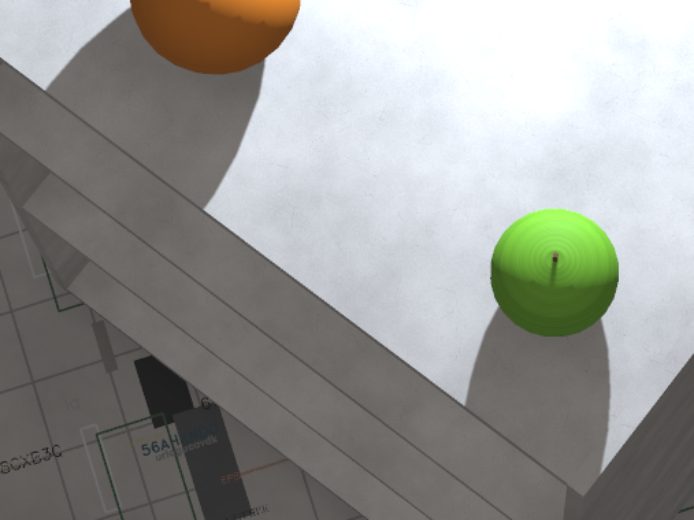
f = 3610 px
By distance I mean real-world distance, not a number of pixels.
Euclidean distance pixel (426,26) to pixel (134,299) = 0.75 meters
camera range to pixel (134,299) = 2.49 meters
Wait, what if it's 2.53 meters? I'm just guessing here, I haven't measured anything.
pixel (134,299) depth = 2.49 meters
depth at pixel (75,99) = 1.77 meters
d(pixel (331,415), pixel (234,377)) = 0.26 meters
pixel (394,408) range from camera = 1.98 meters
